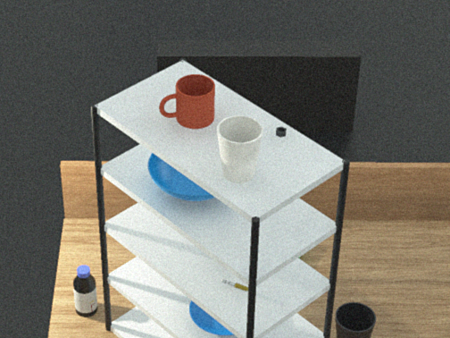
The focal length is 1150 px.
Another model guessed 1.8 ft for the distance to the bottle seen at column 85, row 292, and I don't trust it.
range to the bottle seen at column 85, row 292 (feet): 8.7
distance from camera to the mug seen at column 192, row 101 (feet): 7.1
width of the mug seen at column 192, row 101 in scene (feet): 0.3
